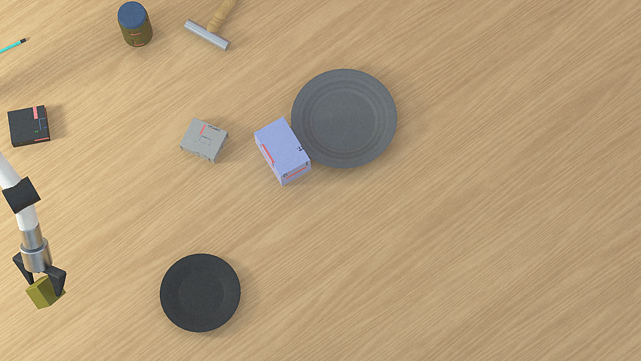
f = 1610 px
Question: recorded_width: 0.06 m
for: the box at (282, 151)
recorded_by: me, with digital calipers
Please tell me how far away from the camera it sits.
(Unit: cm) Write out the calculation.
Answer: Real size ≈ 6.0 cm (given)
Endpoints: (266, 160), (298, 141)
Size in pixels = √((298 - 266)² + (160 - 141)²) = 37 px
Distance = focal length × real size / size in pixels = 1610 × 6.0 / 37 = 261.1 cm
